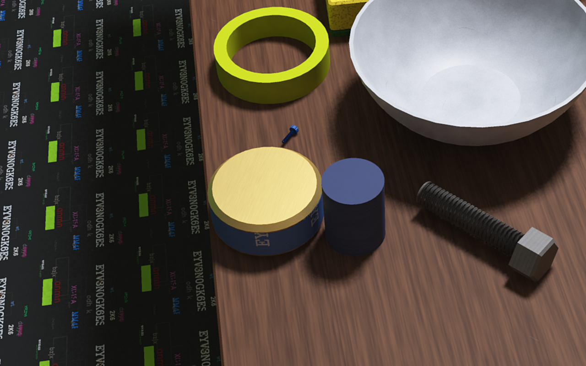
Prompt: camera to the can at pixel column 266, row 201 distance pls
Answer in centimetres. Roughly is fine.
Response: 82 cm

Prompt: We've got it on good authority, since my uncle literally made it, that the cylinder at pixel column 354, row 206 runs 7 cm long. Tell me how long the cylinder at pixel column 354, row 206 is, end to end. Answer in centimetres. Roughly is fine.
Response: 7 cm

